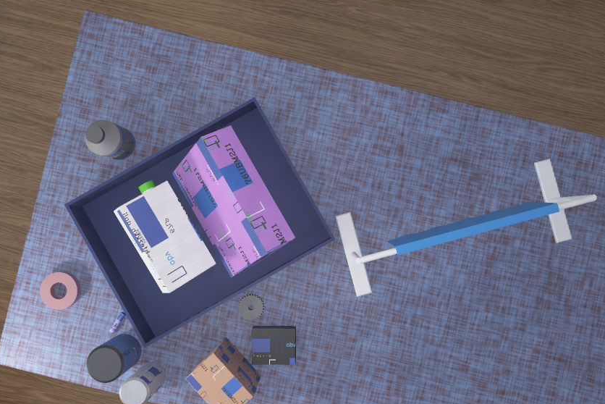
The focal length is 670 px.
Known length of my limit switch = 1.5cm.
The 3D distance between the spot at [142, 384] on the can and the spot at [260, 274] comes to 29cm.
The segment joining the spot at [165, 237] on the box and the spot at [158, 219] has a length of 3cm.
